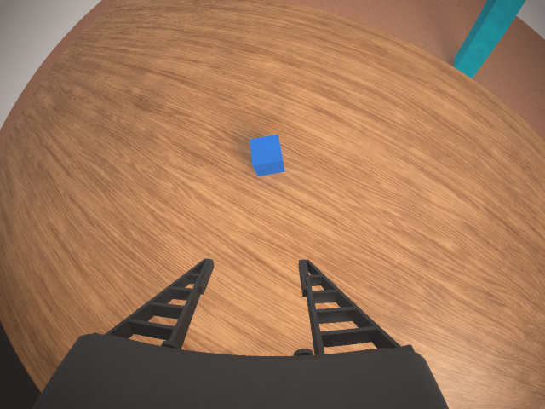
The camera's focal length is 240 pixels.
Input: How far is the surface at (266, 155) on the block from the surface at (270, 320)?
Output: My estimate is 18.4 cm.
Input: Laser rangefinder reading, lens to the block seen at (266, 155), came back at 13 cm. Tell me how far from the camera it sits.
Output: That's 13 cm.
